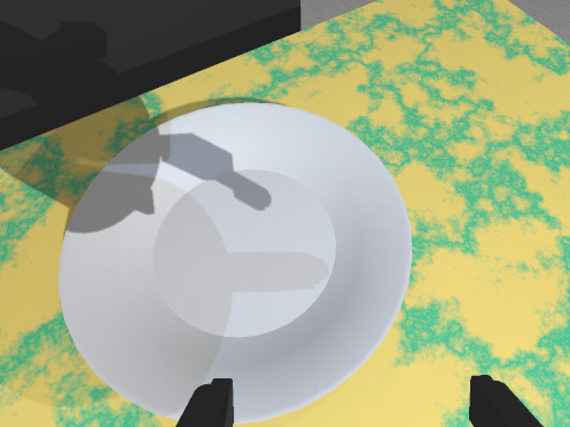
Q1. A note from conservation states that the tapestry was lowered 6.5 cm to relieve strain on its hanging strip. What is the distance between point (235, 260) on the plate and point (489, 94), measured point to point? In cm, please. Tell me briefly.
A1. 24.2 cm or so.

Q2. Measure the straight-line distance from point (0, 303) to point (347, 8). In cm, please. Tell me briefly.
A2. Looks like 152.6 cm.

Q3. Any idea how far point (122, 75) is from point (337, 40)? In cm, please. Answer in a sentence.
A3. I get 48.1 cm.

